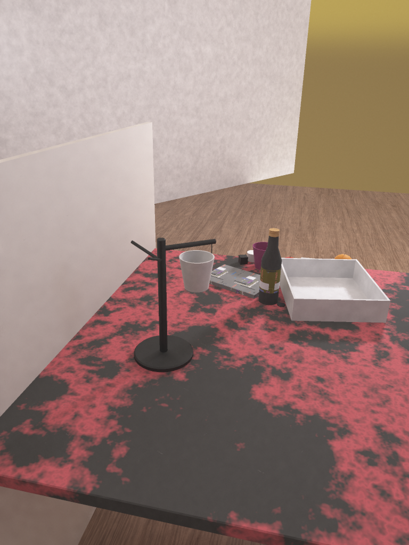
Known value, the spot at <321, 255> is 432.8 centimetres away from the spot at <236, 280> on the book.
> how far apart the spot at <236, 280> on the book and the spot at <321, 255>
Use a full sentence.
In the real scene, the spot at <236, 280> on the book and the spot at <321, 255> are separated by 432.8 centimetres, point to point.
